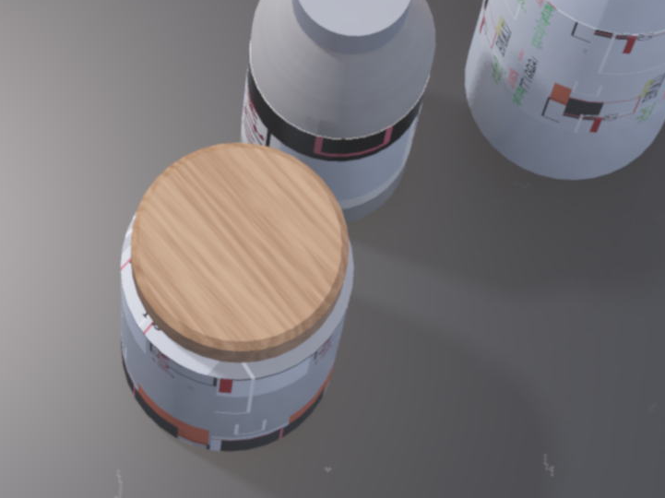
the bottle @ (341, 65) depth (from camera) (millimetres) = 803
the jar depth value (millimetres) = 787
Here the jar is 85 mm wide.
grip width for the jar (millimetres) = 85
